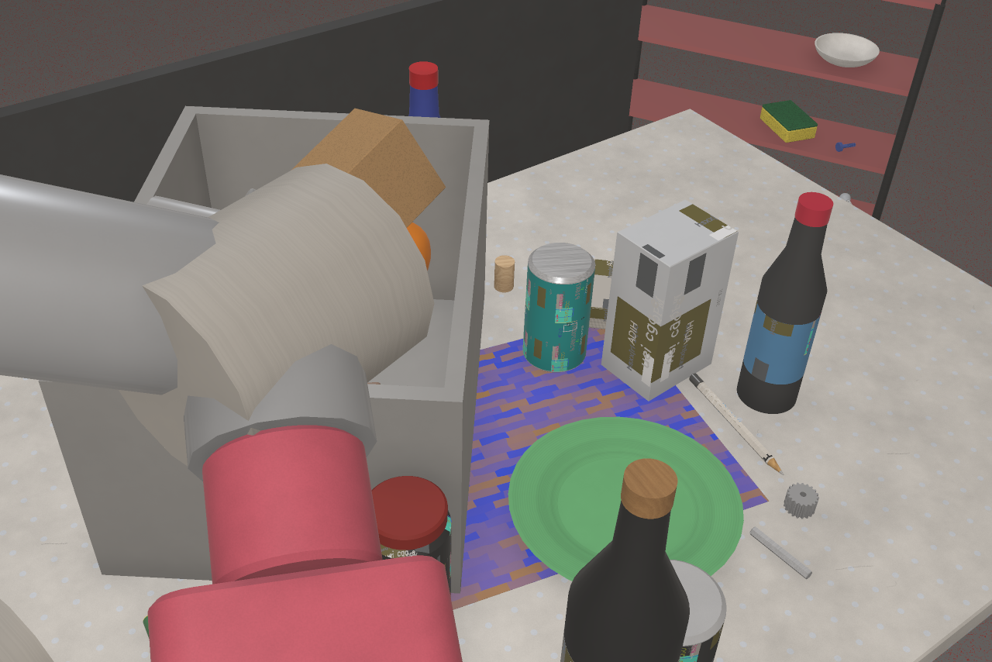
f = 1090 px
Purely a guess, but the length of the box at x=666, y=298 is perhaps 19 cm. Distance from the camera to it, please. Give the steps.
Actual size ≈ 19.8 cm
Edge pixels: (643, 397), (684, 200)
Apparent size = √((684 − 643)² + (397 − 200)²) = 201 px
Depth = focal length × actual size ÷ apparent size = 1090 × 19.8 ÷ 201 = 107.4 cm
